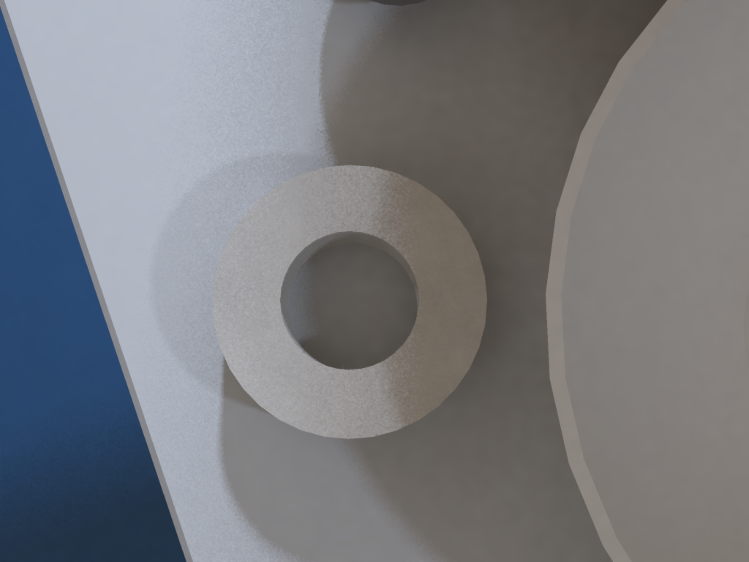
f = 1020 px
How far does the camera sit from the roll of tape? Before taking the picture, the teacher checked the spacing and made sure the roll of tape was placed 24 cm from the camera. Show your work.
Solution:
Depth ≈ 24.0 cm (as stated)
So the depth is 24.0 cm.
